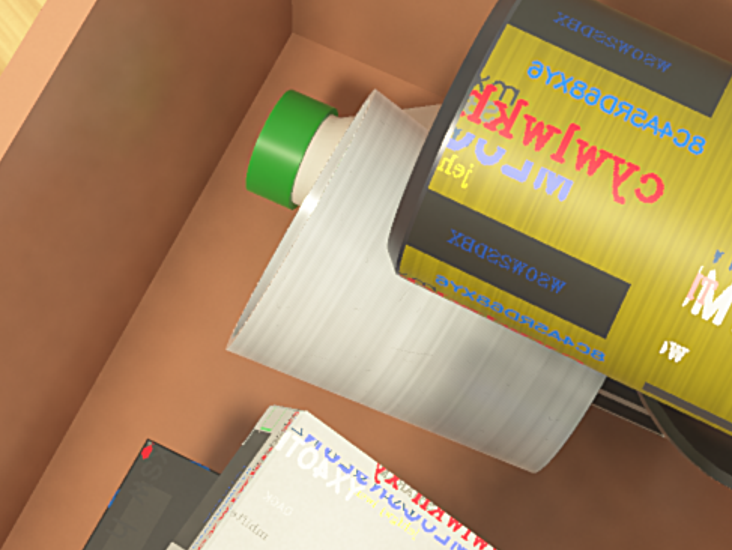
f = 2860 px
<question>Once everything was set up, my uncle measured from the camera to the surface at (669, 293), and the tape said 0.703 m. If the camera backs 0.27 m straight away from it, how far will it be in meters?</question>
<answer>Going by the figure you gave, it's 0.973 m.</answer>
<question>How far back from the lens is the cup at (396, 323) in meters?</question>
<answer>That's 0.787 m.</answer>
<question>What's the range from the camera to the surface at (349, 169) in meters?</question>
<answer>The depth is 0.782 m.</answer>
